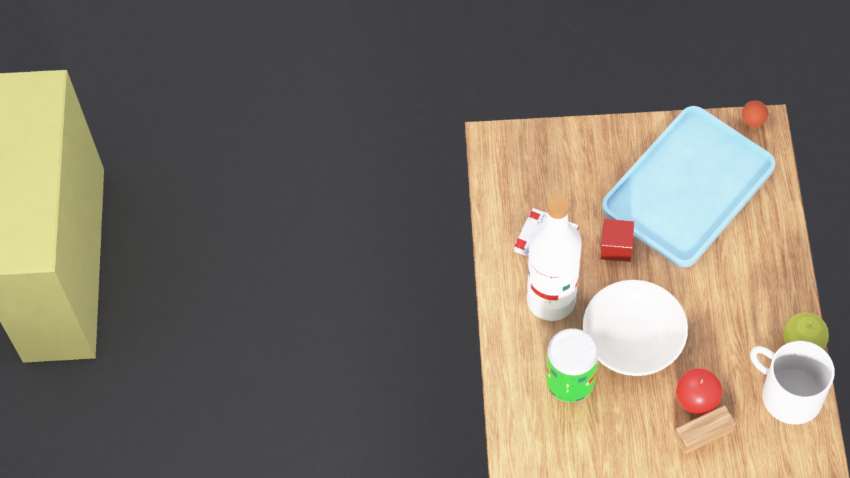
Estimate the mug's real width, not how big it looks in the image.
0.3 ft
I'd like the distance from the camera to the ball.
9.4 ft
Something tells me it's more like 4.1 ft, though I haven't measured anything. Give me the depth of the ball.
9.4 ft
